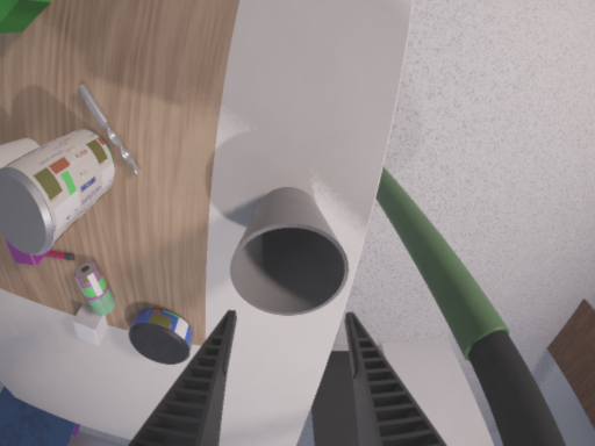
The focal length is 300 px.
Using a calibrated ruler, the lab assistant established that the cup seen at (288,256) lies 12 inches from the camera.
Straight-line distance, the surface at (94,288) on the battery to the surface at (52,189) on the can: 7.5 inches.
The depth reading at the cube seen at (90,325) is 13.6 inches.
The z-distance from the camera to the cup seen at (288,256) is 12 inches.
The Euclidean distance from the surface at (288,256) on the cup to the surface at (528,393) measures 15.7 inches.
